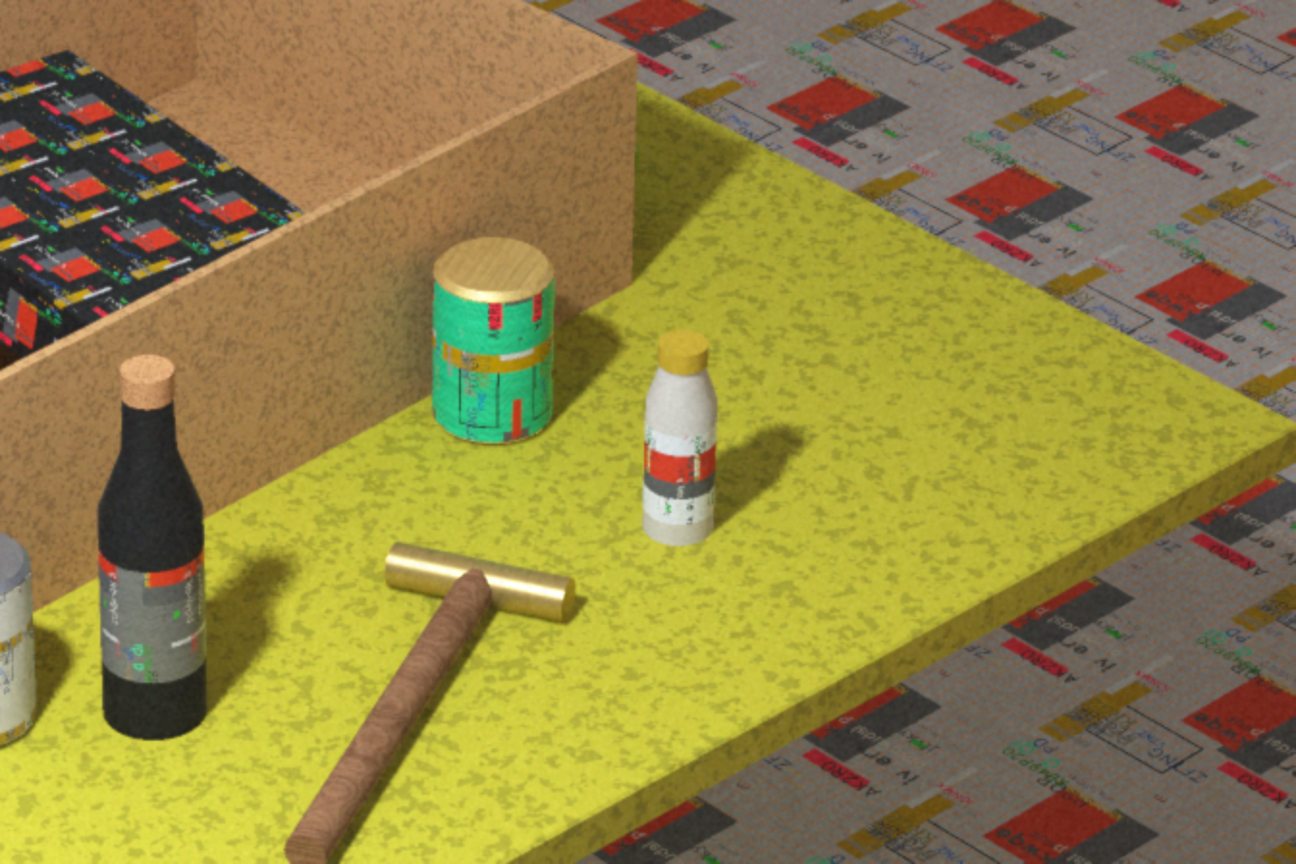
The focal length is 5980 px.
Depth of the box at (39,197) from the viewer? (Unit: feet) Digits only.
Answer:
12.1
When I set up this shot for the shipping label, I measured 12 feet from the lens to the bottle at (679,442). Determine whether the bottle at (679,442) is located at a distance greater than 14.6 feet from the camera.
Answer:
No
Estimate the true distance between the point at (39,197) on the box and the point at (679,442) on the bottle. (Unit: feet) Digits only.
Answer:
1.5
